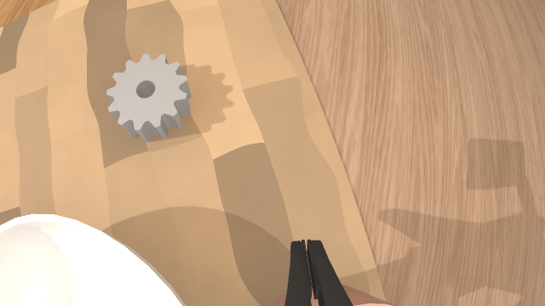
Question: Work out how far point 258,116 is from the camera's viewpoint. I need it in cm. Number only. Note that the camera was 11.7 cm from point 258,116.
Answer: 11.7

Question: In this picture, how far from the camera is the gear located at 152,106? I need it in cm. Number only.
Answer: 9.5

